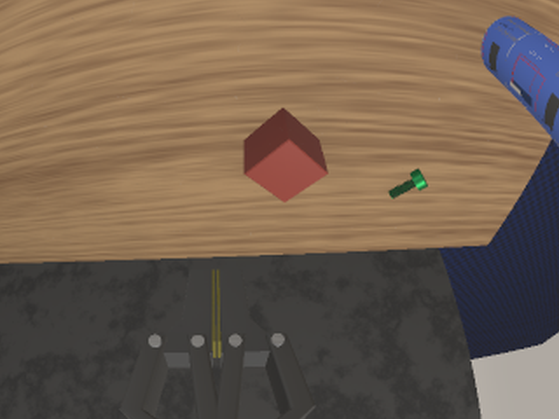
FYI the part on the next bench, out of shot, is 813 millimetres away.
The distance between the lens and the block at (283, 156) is 235 millimetres.
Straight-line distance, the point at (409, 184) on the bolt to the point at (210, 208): 193 millimetres.
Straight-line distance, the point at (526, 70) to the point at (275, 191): 201 millimetres.
